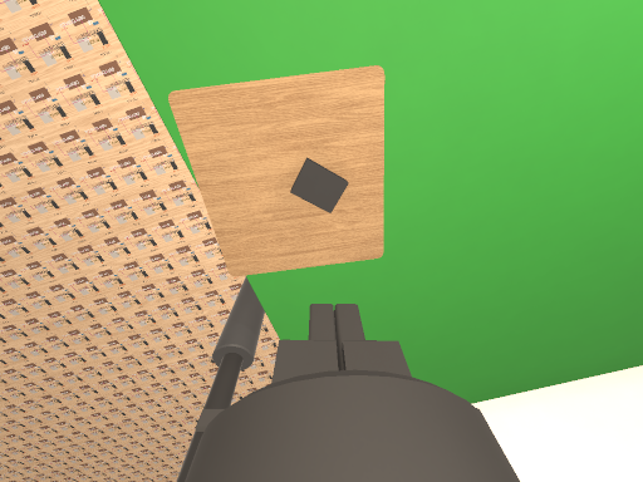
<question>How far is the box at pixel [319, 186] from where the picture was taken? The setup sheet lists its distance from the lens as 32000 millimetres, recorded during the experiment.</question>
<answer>That 32000 millimetres doesn't fit this picture. I'd estimate 338 millimetres.</answer>
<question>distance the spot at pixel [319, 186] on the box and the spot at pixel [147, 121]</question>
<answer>1187 millimetres.</answer>
